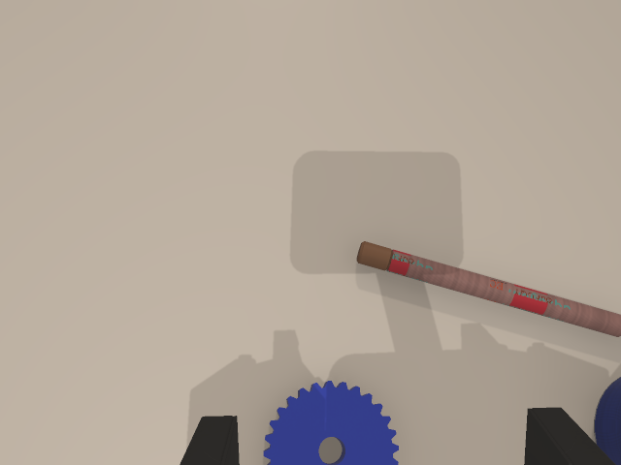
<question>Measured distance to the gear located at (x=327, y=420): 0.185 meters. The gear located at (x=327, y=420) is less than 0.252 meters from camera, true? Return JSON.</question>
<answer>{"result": true}</answer>
